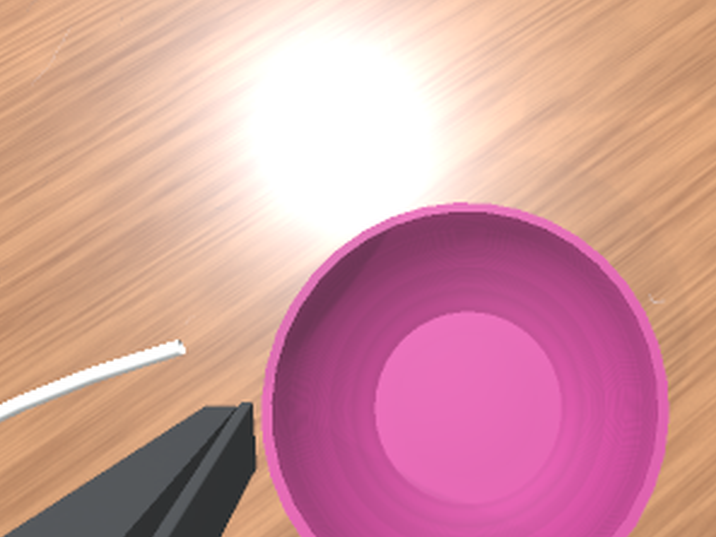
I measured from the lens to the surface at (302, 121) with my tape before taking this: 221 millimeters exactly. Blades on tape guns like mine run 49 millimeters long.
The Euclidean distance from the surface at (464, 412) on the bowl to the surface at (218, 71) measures 129 millimeters.
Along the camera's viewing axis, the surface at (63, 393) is 207 millimeters out.
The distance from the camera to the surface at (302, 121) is 221 millimeters.
